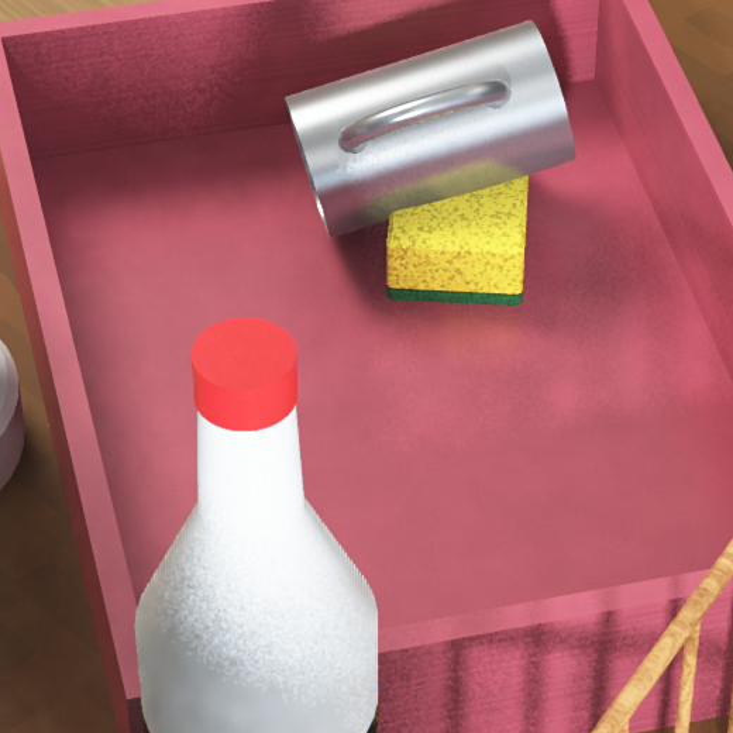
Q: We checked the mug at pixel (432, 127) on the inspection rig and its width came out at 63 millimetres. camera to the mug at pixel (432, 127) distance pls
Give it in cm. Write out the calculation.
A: True size ~ 6.3 cm (given)
Endpoints: (410, 58), (454, 197)
Size in pixels = sqrt((454 - 410)**2 + (197 - 58)**2) = 146 px
Focal length ~ 2950 px
Distance from the camera = focal length * true size / size in pixels = 2950 * 6.3 / 146 = 127.3 cm
